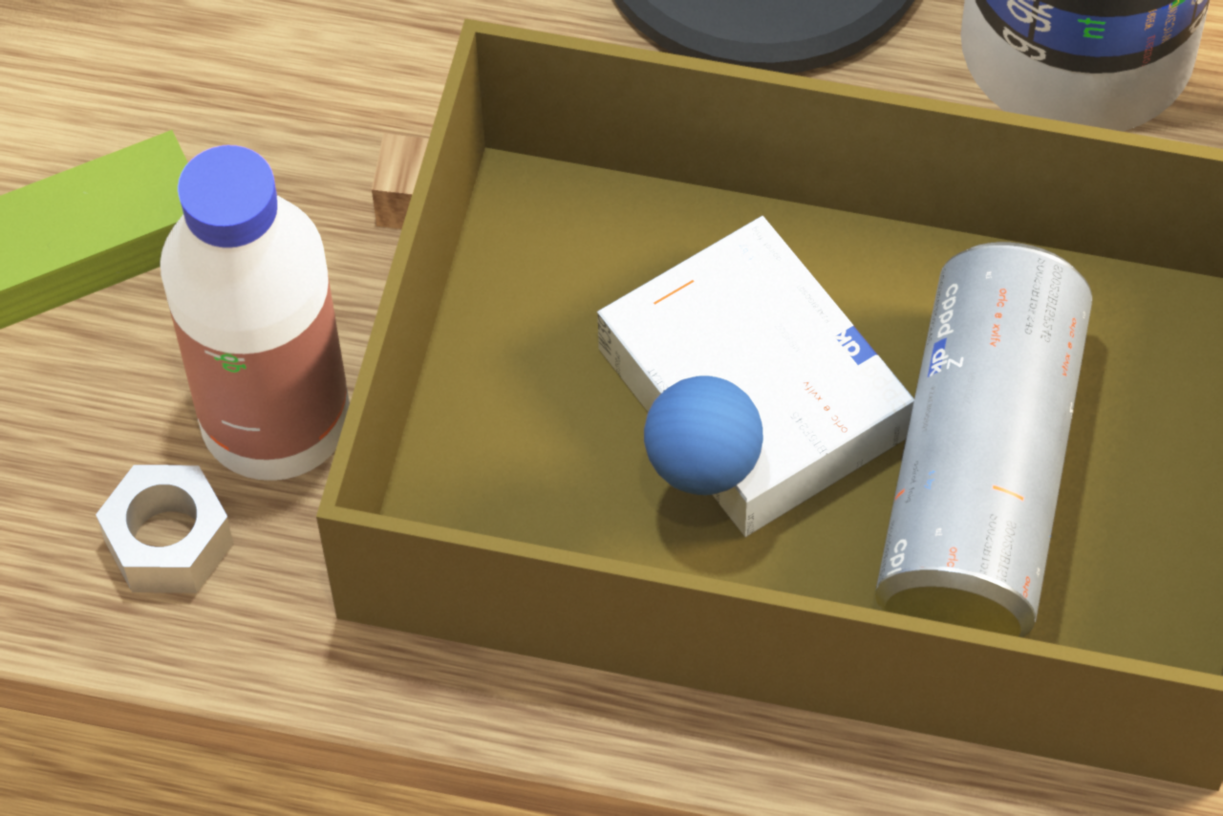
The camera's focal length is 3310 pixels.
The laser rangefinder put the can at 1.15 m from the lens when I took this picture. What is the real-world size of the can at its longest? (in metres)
0.14 m end to end.
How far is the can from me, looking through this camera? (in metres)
The depth is 1.15 m.
